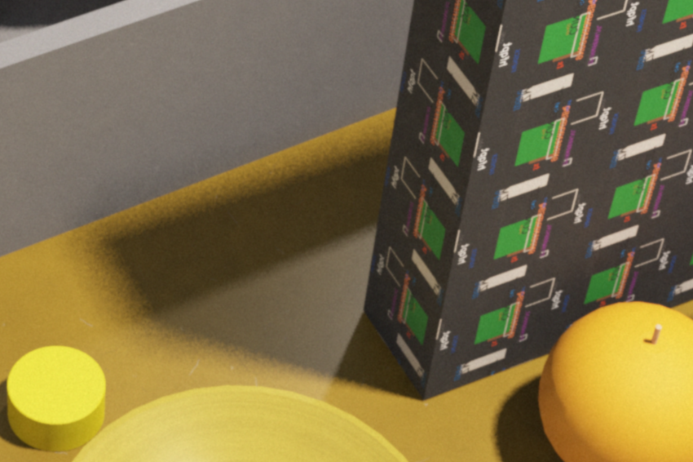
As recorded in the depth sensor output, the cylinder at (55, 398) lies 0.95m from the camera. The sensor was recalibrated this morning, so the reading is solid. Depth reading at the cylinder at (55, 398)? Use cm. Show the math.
Distance ~ 95.0 cm (your figure)
Answer: 95.0 cm
